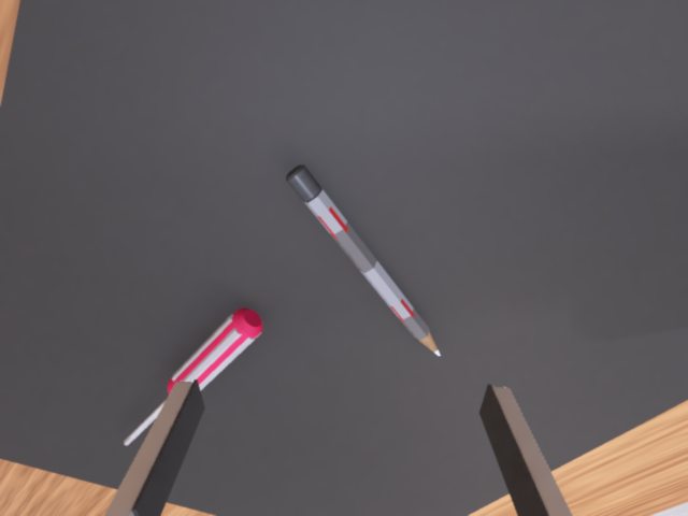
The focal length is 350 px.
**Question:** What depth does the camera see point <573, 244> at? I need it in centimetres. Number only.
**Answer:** 16.8

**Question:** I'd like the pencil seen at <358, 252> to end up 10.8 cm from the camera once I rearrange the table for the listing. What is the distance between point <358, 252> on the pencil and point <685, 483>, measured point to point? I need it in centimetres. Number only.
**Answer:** 37.1

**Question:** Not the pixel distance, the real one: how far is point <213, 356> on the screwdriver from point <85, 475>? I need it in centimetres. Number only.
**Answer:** 19.9

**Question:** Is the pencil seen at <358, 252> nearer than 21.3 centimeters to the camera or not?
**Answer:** yes

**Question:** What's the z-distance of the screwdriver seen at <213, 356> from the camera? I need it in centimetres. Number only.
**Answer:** 17.9

